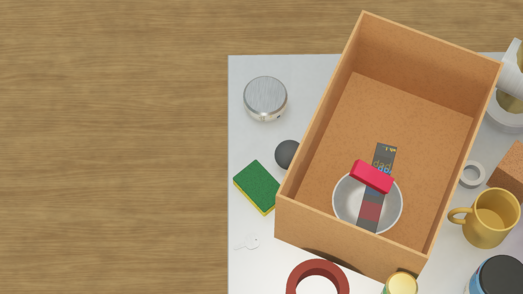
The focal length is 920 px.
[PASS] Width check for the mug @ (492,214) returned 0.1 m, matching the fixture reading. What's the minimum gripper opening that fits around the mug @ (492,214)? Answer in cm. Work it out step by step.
True size = 10.0 cm (given)
No estimate is needed, so the answer is 10.0 cm.
